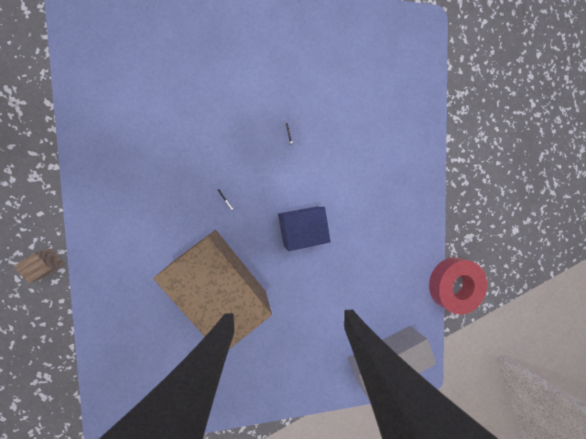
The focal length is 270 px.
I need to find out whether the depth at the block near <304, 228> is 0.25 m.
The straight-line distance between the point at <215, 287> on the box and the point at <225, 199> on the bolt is 0.1 m.
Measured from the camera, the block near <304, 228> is 0.28 m away.
